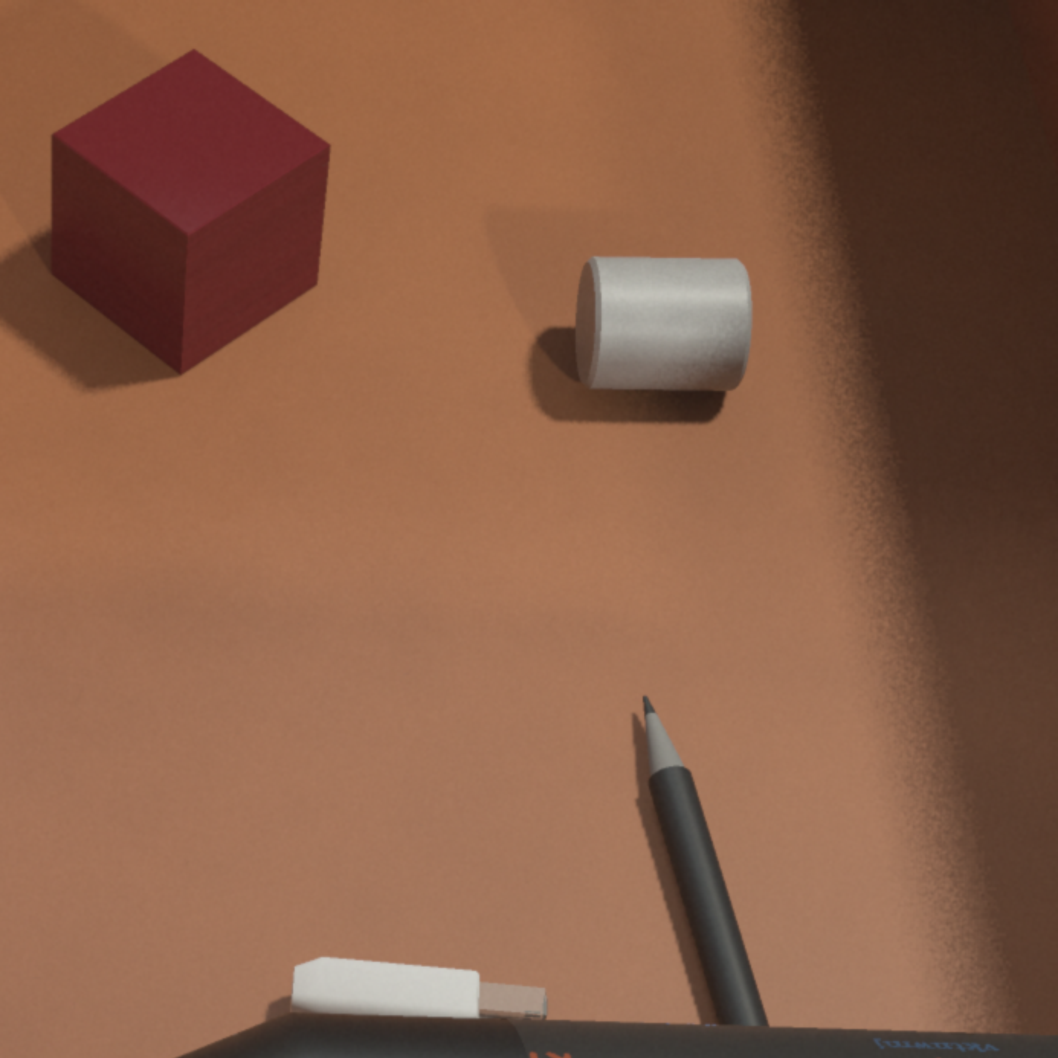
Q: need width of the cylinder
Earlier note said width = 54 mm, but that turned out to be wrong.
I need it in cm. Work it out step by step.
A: Depth ~ 76.7 cm
Edges: (576, 322), (750, 325)
Size in pixels = sqrt((750 - 576)**2 + (325 - 322)**2) = 174 px
Focal length ~ 2990 px
Actual size = depth * size in pixels / focal length = 76.7 * 174 / 2990 = 4.5 cm
